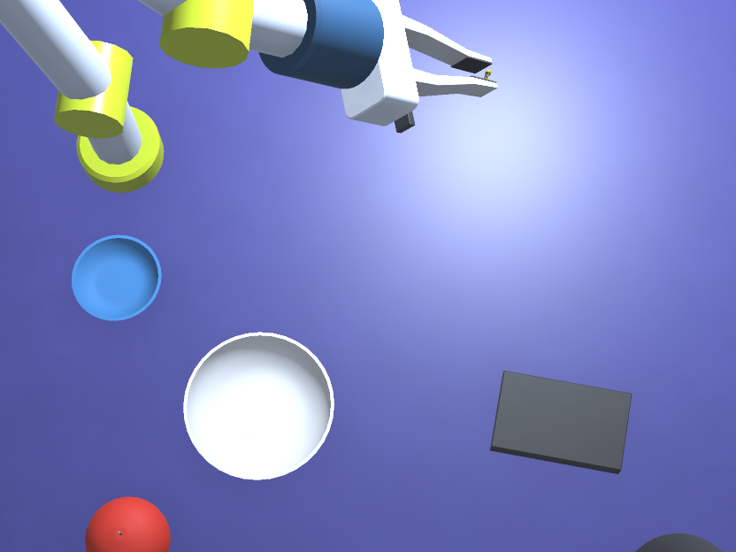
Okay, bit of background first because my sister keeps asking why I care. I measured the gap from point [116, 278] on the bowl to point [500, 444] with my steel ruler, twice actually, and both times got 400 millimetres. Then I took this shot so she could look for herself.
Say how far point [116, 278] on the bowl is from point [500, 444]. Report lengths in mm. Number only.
400
